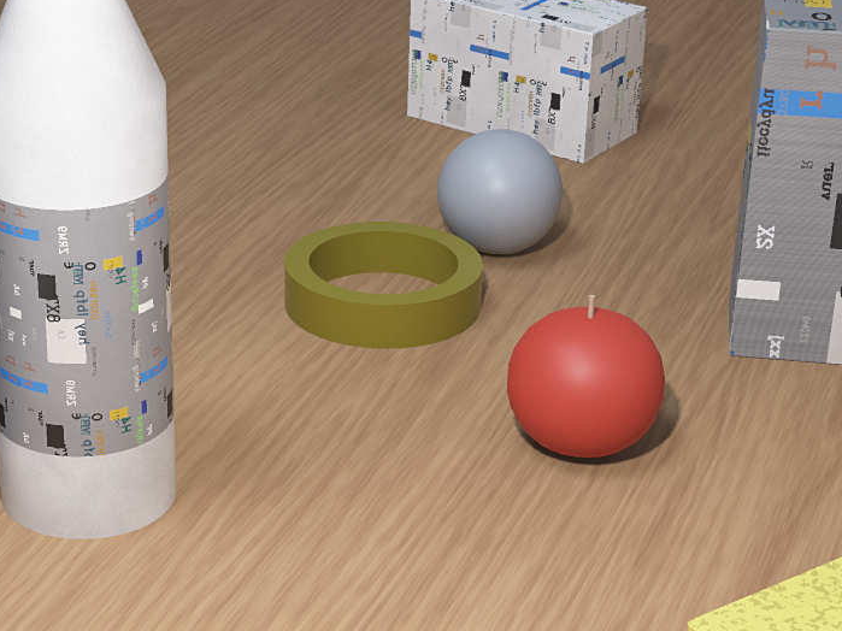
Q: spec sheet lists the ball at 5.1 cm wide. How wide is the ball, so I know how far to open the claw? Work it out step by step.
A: Physical size = 5.1 cm (given)
Answer: 5.1 cm
